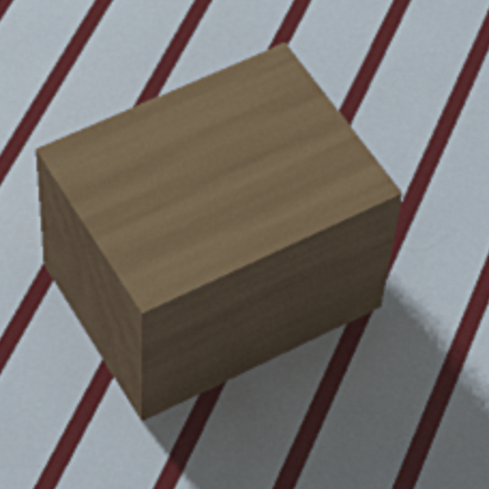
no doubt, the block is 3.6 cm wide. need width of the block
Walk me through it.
Physical size = 3.6 cm (from the question)
Answer: 3.6 cm
